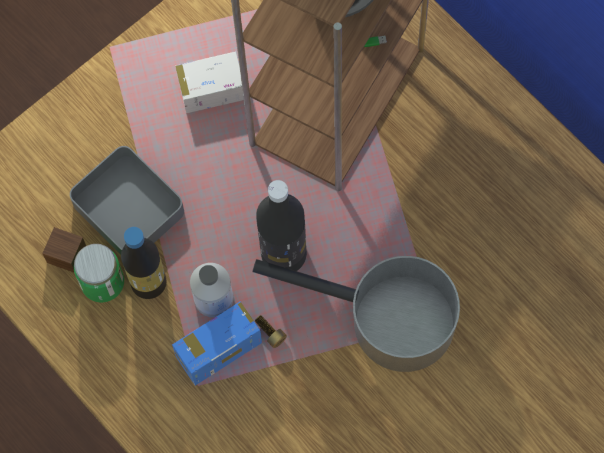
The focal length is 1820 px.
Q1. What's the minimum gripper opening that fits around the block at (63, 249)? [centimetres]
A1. Just about 5 cm.

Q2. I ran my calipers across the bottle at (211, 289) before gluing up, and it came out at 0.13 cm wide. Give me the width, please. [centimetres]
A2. 0.13 cm can't be right. It looks like about 6 cm.

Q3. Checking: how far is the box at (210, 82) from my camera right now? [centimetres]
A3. Approximately 307 cm.

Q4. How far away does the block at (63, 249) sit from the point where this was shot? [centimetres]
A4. It's roughly 298 cm from the lens.

